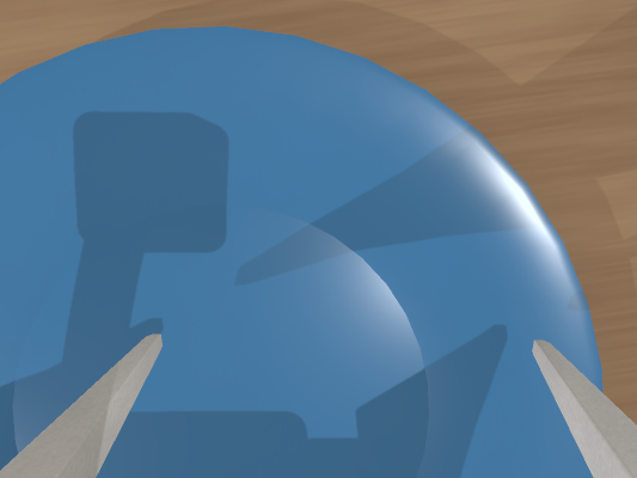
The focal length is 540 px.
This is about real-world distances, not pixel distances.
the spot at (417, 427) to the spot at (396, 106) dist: 9 cm
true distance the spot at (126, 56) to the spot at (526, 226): 11 cm
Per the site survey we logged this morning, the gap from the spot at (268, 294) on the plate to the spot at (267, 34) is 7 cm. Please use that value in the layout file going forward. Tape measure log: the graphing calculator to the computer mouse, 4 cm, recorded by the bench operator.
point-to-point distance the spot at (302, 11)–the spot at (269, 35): 2 cm
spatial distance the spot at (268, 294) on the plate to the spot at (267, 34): 7 cm
